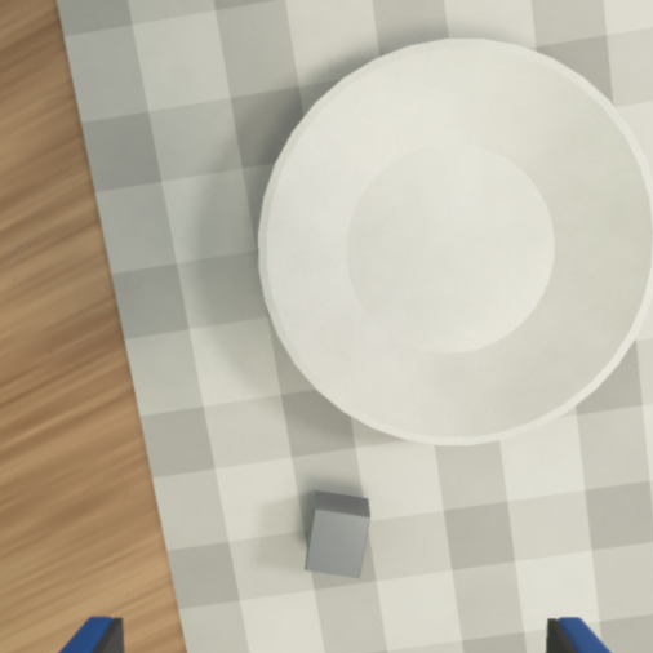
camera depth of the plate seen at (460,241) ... 24.4 centimetres
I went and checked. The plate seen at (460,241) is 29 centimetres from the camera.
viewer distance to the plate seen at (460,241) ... 29 centimetres
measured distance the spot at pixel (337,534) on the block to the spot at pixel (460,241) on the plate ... 14.3 centimetres
